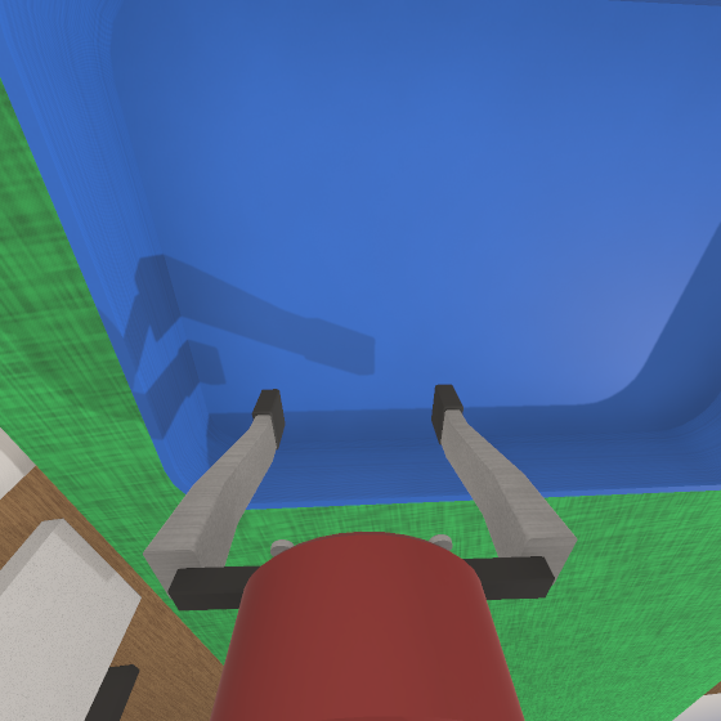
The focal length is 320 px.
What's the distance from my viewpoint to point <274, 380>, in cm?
15.8 centimeters
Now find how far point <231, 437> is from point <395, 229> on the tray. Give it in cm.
13.4 centimeters
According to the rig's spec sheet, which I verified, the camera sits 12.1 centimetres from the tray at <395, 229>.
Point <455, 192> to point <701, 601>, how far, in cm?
45.6 centimeters
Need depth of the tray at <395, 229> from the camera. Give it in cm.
12.1 centimeters
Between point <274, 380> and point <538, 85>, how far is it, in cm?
14.6 centimeters
